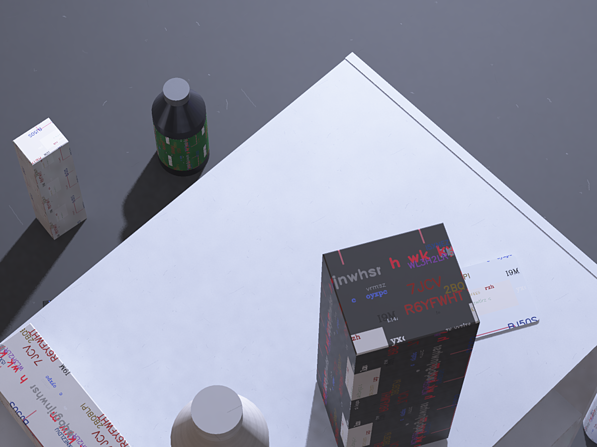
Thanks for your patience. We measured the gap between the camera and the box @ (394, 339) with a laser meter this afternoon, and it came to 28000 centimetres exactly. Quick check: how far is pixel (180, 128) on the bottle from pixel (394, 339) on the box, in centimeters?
Roughly 96.7 centimetres.
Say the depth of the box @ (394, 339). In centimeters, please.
It looks closer to 91.1 centimetres, so I'd double-check that 28000 centimetres.
